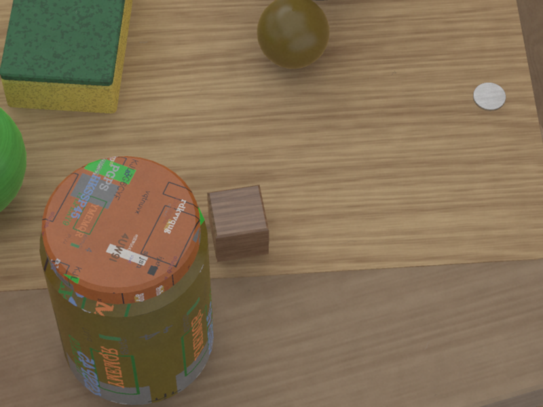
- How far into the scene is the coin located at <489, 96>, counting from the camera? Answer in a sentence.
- It's 0.94 m away.
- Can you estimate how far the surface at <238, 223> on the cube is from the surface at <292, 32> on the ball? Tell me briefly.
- Around 0.125 m.
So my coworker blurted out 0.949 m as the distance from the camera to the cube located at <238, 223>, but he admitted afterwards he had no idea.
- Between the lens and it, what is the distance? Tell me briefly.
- About 0.864 m from the camera.
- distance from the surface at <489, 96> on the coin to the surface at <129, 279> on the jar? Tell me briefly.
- ~0.299 m
